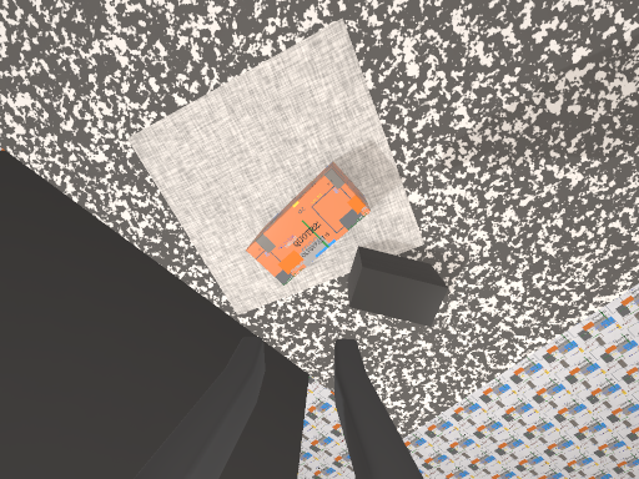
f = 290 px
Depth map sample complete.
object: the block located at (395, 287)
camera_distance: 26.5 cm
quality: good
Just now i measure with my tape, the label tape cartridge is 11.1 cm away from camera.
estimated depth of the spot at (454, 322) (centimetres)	33.5
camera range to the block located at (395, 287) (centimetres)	26.5
